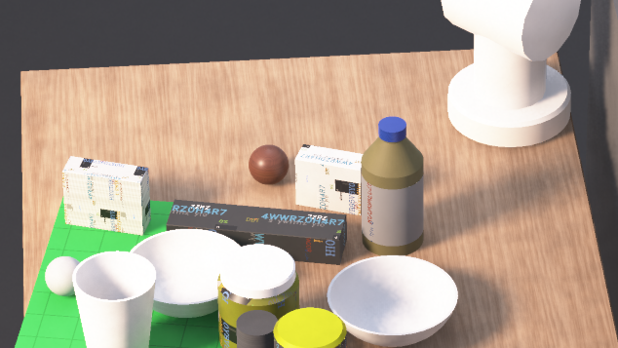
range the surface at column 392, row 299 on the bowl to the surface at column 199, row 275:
0.7 feet
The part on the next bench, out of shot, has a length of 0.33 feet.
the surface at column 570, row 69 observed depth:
19.3 feet
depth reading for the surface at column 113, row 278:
13.5 feet
